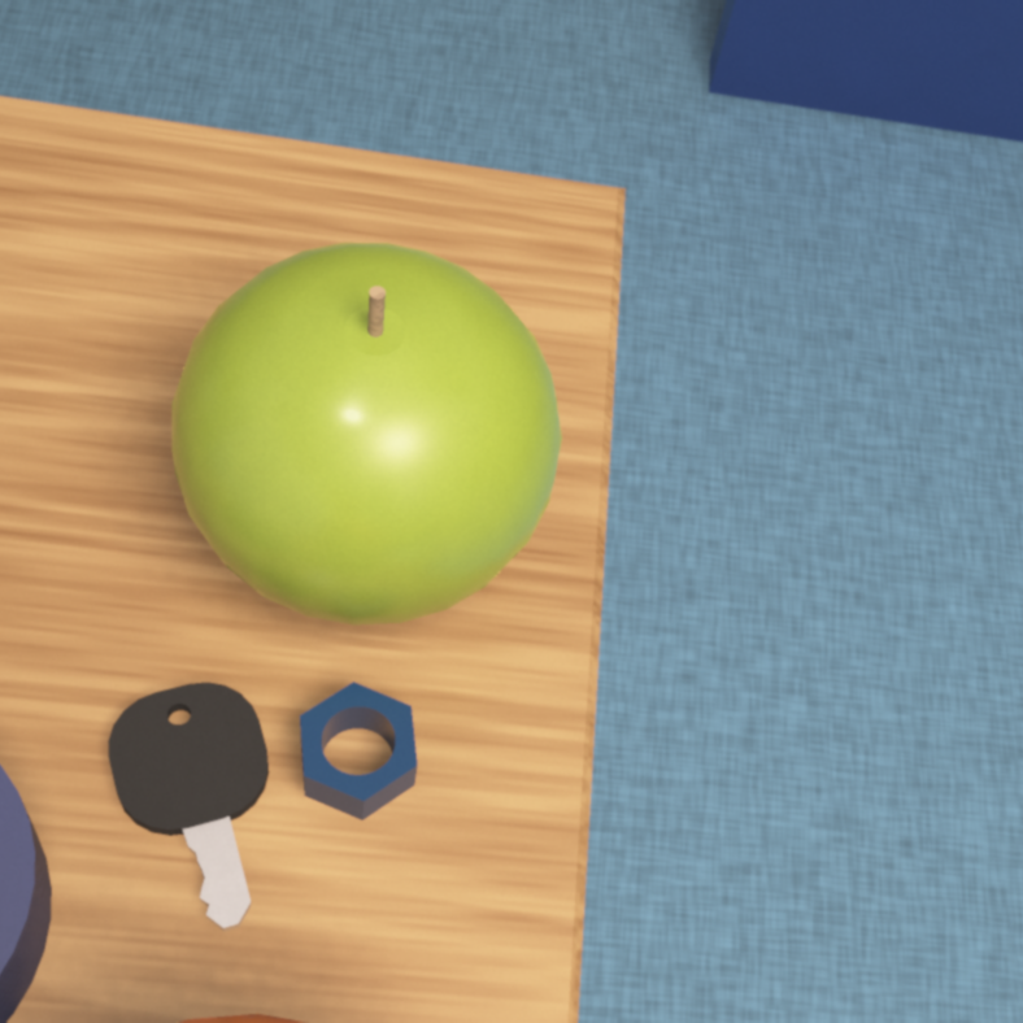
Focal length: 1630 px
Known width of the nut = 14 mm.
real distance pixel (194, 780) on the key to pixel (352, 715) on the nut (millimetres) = 21
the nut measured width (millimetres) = 14
